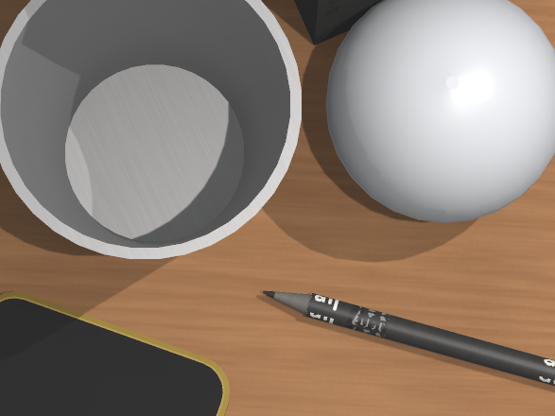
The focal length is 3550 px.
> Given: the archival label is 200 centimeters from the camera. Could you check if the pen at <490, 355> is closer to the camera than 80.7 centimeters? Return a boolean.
False
